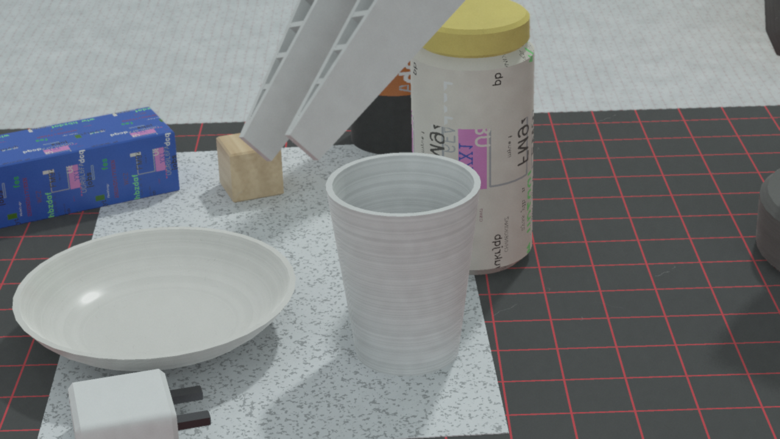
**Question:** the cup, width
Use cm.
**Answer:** 6.2 centimetres

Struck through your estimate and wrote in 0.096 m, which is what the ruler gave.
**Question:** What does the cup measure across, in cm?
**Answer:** 9.6 centimetres

